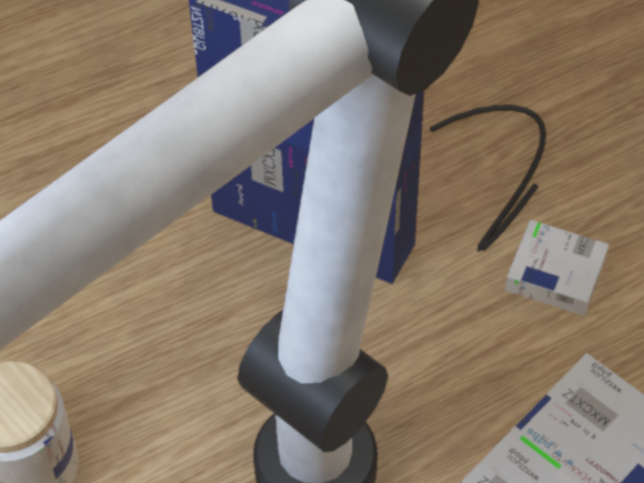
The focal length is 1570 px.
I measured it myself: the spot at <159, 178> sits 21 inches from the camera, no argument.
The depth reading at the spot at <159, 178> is 21 inches.
